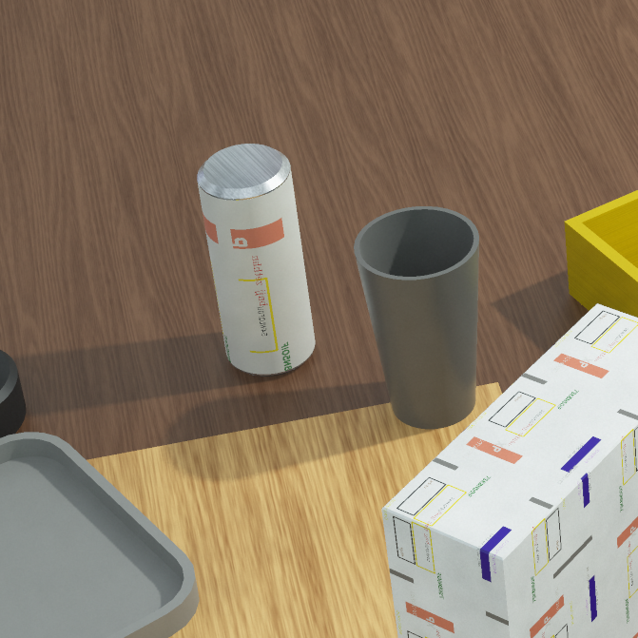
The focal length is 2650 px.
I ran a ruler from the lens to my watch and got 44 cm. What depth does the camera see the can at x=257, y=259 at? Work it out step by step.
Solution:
Actual size ≈ 14.0 cm
Endpoints: (239, 145), (272, 376)
Size in the image = √((272 - 239)² + (376 - 145)²) = 233 px
Distance from the camera = focal length · actual size / size in the image = 2650 · 14.0 / 233 = 159.2 cm
